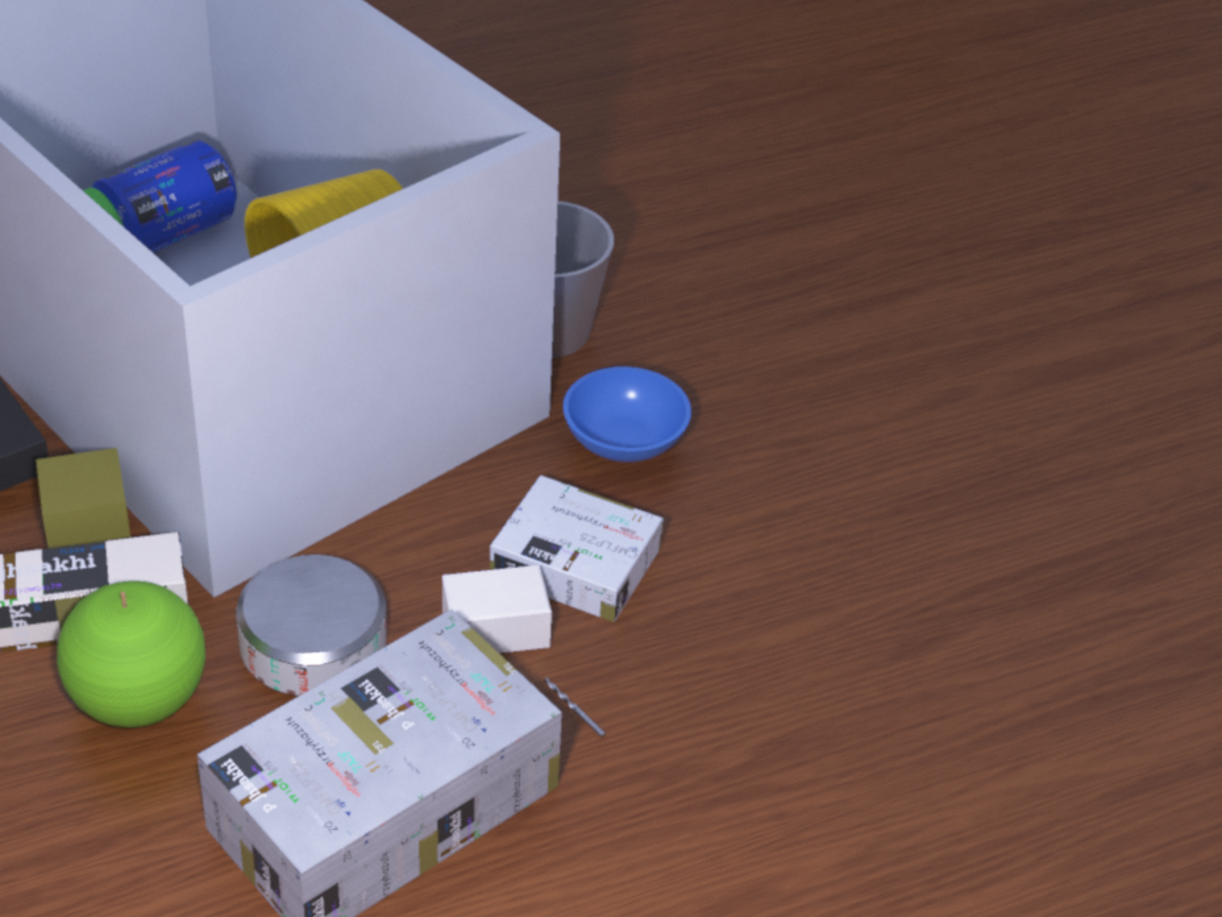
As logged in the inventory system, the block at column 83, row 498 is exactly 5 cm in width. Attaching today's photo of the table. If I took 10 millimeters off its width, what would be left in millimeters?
Going by the figure you gave, it's 40 millimeters.

